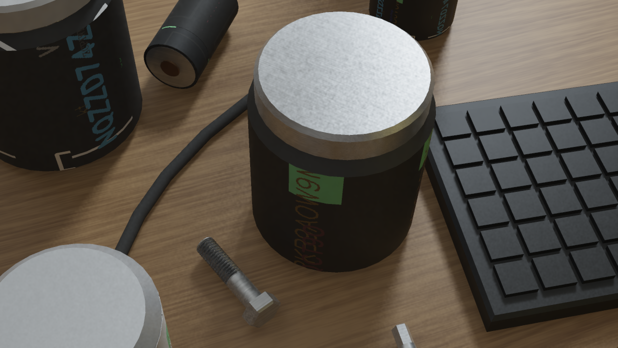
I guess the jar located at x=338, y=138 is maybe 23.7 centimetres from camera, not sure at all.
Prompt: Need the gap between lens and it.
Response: Approximately 31 centimetres.

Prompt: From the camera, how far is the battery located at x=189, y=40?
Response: The camera is 43.9 centimetres from the battery located at x=189, y=40.

